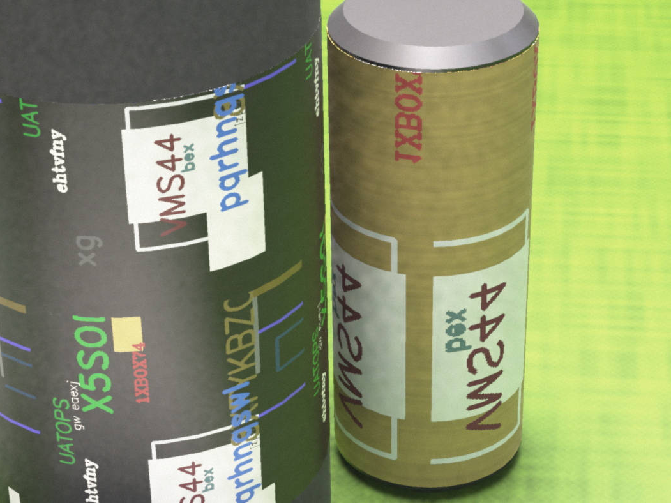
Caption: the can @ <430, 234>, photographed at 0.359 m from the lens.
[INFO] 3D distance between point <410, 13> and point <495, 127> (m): 0.027
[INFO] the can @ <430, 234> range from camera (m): 0.359
